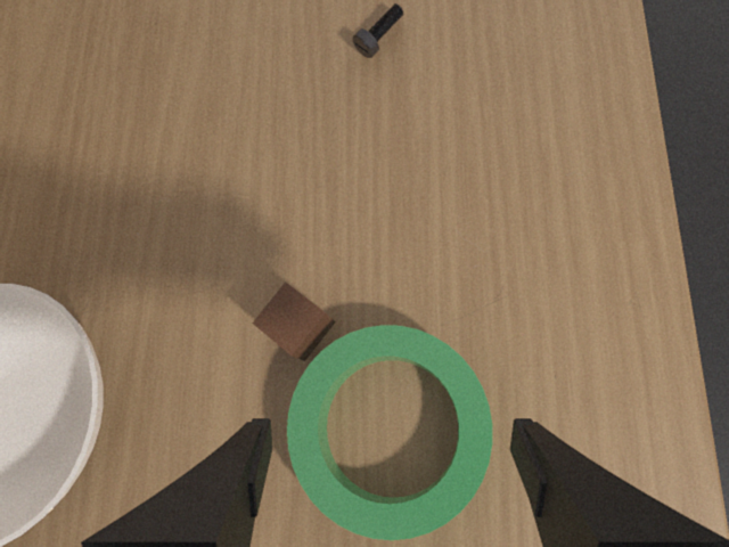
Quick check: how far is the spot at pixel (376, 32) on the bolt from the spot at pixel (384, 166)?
3.7 inches
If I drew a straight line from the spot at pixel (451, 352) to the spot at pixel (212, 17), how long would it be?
12.1 inches
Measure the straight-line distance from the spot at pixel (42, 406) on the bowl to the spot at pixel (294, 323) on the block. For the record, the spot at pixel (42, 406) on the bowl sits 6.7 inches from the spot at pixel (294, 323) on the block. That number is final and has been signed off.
6.7 inches
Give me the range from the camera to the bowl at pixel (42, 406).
12.9 inches
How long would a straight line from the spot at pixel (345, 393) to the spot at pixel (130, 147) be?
8.9 inches
